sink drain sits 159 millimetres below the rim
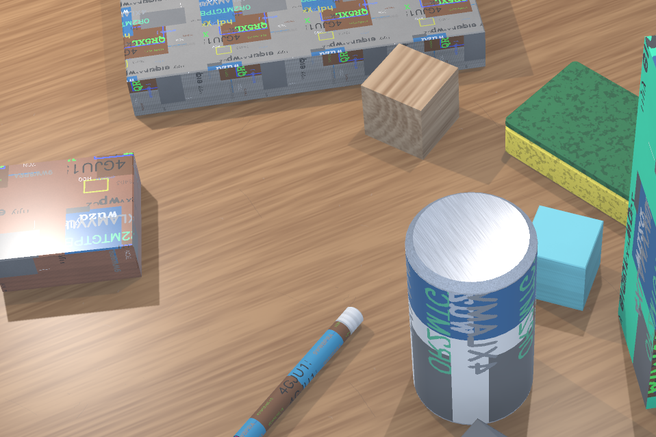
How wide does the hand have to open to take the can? 64 millimetres
